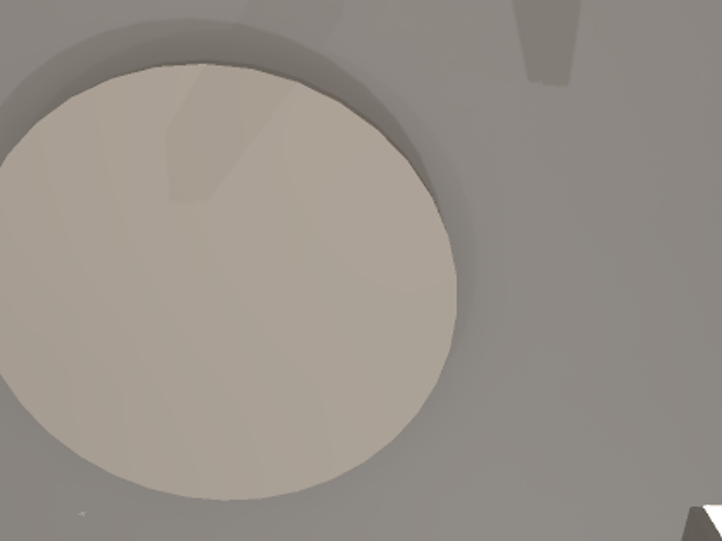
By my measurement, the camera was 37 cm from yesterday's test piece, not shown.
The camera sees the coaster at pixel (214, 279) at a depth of 13.7 cm.
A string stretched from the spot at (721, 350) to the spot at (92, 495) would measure 12.6 cm.
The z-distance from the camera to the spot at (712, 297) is 14.5 cm.
